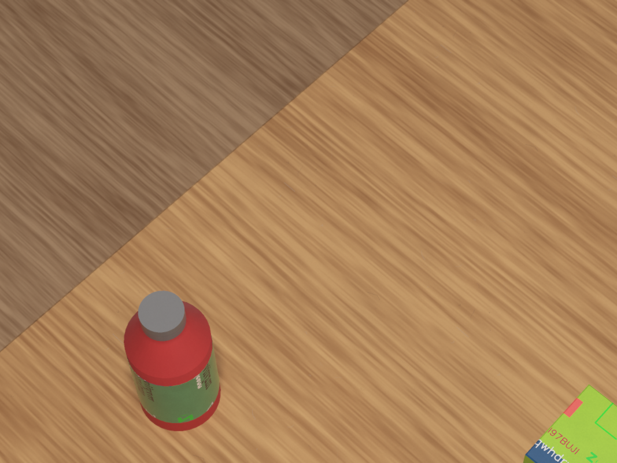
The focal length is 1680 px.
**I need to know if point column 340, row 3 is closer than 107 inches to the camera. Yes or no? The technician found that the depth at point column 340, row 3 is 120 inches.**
no

